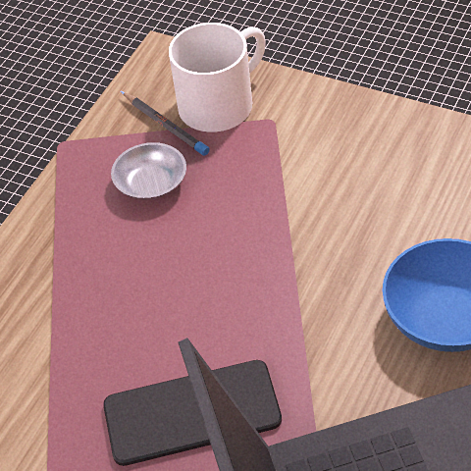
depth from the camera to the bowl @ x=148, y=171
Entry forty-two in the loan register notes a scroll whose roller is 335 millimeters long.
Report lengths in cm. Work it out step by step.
Physical span ≈ 7.7 cm
Opposite edges: (111, 171), (185, 171)
Span in pixels = 185 - 111 = 74 px
Focal length ≈ 1240 px
Depth = focal length × physical span / span in pixels = 1240 × 7.7 / 74 = 129.0 cm
